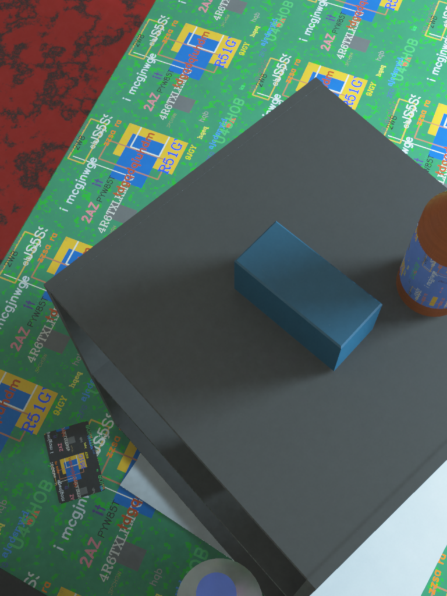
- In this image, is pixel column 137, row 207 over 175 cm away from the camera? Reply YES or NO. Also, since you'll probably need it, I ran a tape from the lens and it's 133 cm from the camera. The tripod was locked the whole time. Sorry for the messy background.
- NO
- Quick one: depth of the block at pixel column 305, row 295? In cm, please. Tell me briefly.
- The depth of the block at pixel column 305, row 295 is 68 cm.
